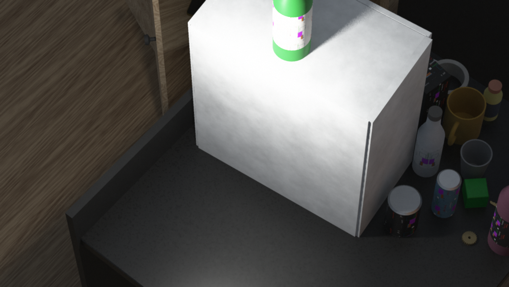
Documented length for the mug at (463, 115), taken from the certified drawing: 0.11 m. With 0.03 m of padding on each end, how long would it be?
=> 0.17 m
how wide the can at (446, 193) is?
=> approximately 0.04 m
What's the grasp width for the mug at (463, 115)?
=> approximately 0.07 m
